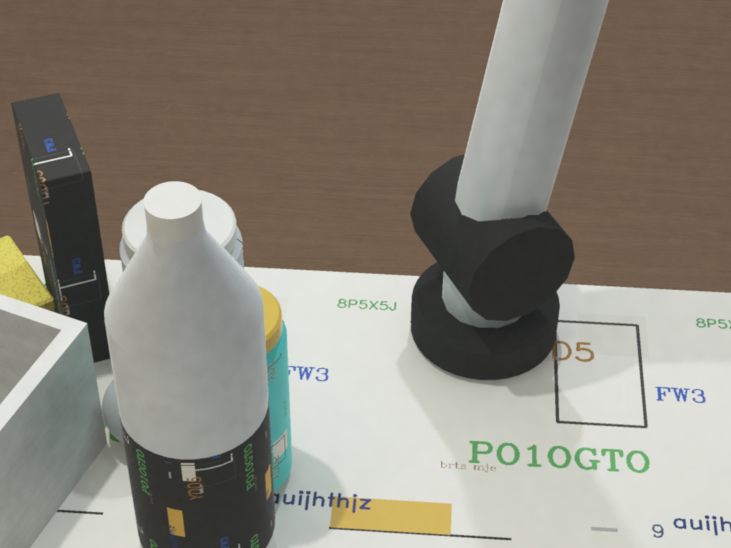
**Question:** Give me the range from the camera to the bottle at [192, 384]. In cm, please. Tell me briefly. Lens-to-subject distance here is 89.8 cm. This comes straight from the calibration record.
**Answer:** According to the information above, 89.8 cm.

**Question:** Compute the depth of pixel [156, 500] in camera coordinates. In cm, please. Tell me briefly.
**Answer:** 98.3 cm from the camera.

